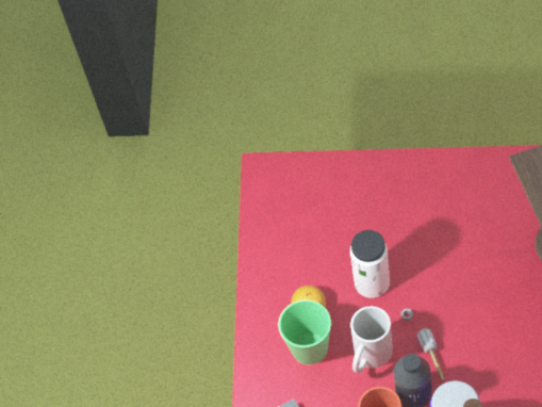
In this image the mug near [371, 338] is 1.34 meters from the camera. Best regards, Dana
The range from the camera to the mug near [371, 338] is 1.34 meters.
